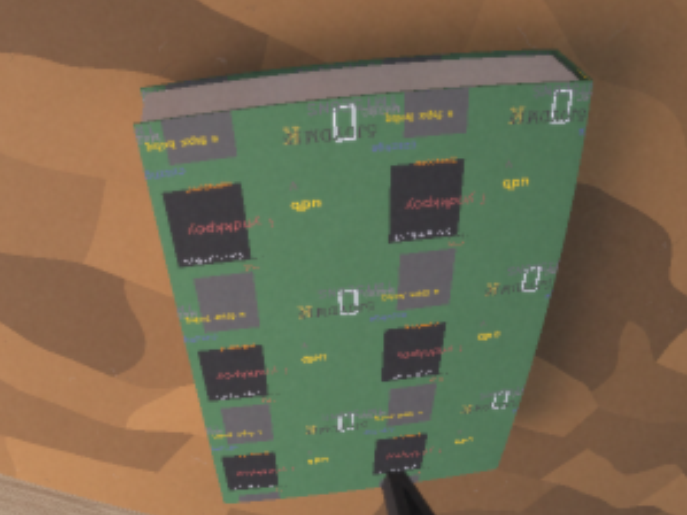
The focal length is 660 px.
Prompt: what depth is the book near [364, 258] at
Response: Roughly 23.4 cm.

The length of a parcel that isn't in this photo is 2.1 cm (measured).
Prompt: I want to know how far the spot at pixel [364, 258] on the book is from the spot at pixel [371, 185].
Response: It comes to 3.1 cm.

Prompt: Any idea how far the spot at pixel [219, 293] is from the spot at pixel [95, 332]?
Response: That's roughly 7.8 cm.

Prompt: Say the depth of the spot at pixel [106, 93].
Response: Looks like 20.6 cm.

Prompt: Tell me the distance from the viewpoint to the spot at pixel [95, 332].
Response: It's roughly 27.2 cm from the lens.

